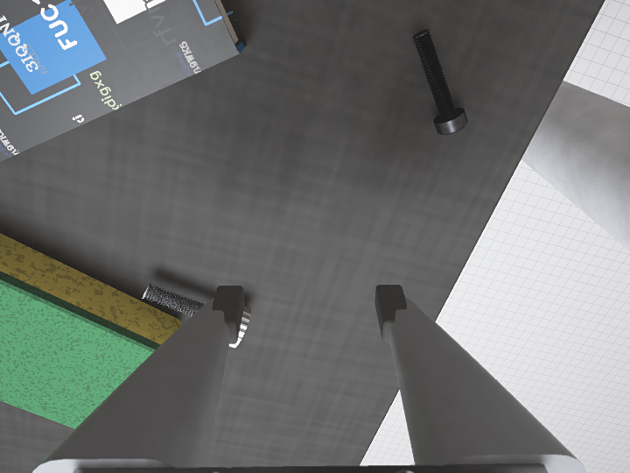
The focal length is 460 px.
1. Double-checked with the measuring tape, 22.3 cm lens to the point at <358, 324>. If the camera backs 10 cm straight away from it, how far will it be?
32.3 cm
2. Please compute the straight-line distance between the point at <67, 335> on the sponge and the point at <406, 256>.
14.6 cm
